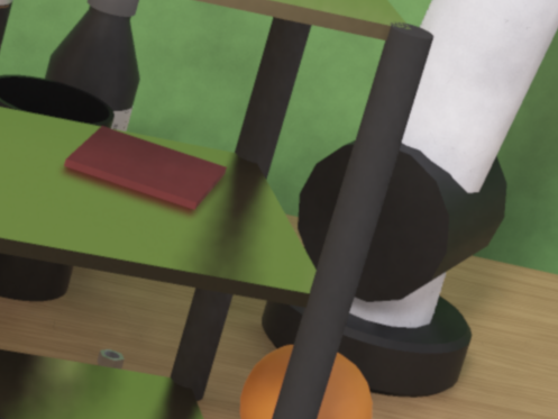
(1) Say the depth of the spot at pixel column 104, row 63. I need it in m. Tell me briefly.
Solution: About 1.54 m.
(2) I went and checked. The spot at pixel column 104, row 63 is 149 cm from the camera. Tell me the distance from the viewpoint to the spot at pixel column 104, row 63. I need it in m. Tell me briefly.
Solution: Depth: 1.49 m.
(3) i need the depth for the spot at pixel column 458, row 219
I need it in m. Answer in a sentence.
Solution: The depth is 1.45 m.
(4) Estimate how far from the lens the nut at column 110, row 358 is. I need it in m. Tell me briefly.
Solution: 1.4 m.
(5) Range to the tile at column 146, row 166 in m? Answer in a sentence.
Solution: That's 1.28 m.
